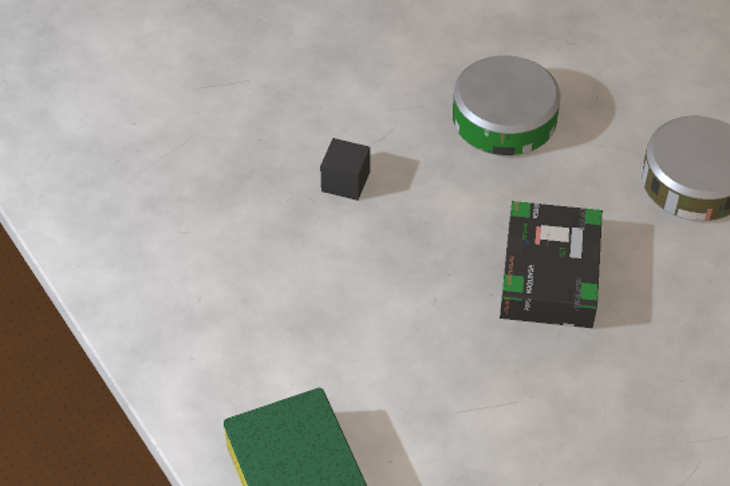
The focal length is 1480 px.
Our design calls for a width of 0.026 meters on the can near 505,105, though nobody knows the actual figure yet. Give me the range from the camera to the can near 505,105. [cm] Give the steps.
Real size ≈ 8.3 cm
Edges: (453, 105), (559, 105)
Size in the image = 559 - 453 = 106 px
Depth = focal length × real size / size in the image = 1480 × 8.3 / 106 = 115.9 cm
